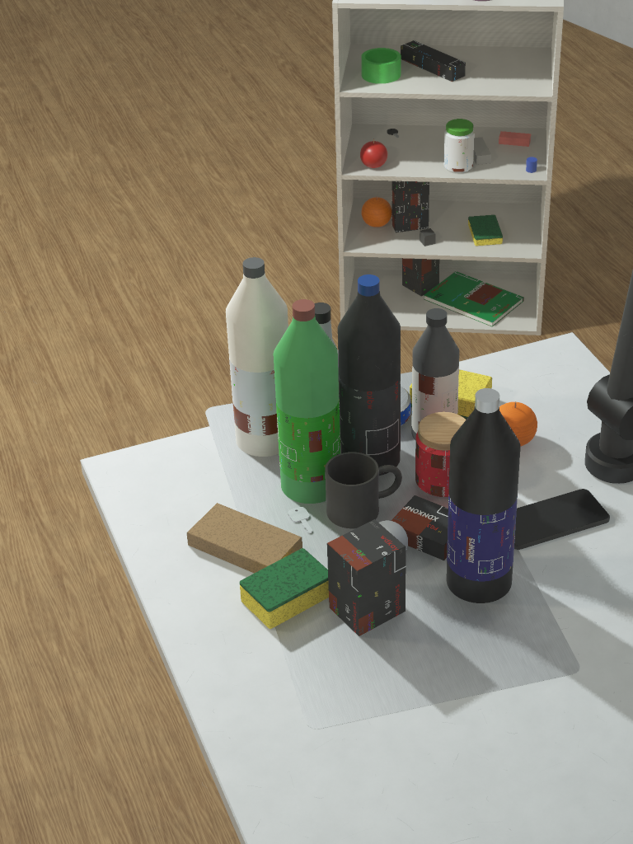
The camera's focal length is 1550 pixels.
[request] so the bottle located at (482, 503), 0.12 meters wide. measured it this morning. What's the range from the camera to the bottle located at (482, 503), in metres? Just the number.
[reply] 2.71
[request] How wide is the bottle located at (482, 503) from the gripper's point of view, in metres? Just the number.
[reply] 0.12
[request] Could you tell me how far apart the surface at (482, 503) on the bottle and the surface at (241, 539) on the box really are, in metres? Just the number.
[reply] 0.51
